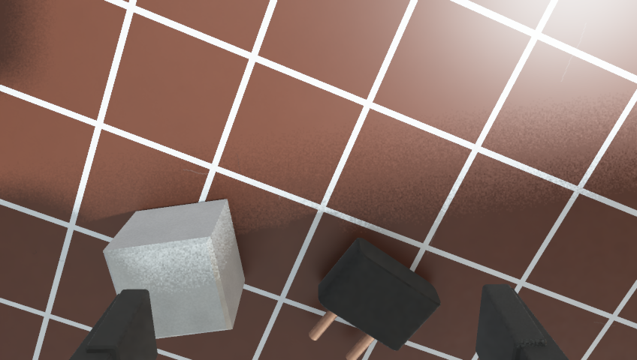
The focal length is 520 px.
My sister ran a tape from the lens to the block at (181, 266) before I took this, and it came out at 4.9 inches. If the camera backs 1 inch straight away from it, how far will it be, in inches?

5.9 inches

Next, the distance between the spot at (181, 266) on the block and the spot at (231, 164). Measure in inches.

1.3 inches

